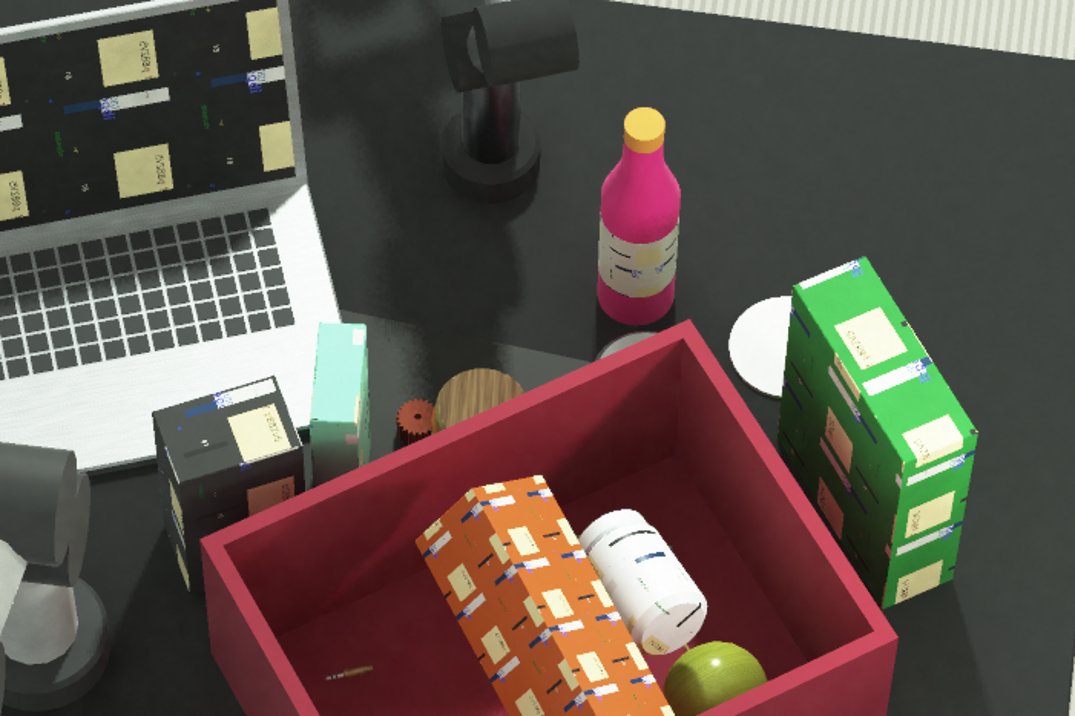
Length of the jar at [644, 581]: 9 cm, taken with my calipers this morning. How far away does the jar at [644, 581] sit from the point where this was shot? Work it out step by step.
True span ≈ 9.0 cm (your figure)
Edge pixels: (610, 513), (683, 645)
Span in the image = √((683 - 610)² + (645 - 513)²) = 151 px
Focal length ≈ 4650 px
Depth = focal length · true span / span in the image = 4650 · 9.0 / 151 = 277.2 cm
